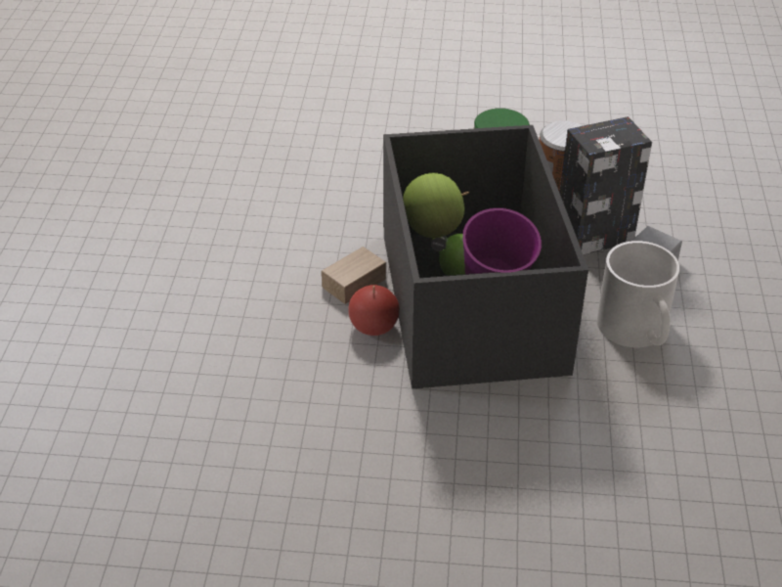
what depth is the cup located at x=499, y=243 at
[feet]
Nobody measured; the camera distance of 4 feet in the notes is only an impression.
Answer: 5 feet
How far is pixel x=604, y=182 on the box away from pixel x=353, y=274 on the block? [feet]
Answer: 1 foot
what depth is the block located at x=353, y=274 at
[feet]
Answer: 5 feet
